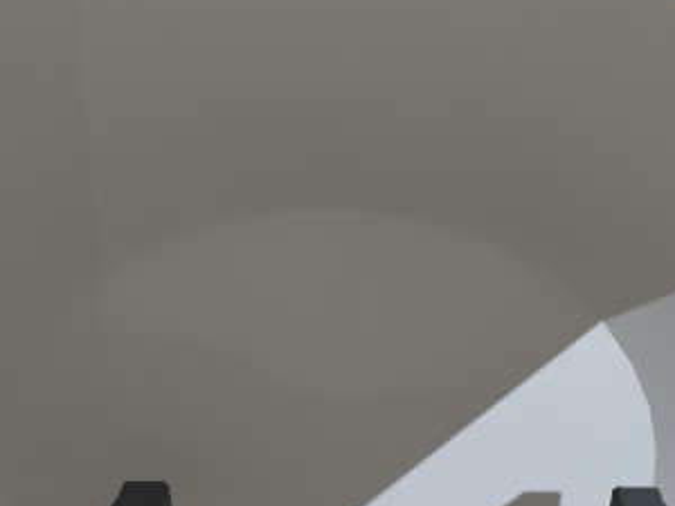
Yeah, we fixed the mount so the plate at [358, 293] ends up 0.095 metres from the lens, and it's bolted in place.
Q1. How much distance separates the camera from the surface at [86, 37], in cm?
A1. 6.7cm

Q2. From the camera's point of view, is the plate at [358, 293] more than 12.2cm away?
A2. No

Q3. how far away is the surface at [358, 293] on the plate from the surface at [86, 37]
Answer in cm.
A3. 4.2cm

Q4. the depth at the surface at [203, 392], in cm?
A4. 10.2cm

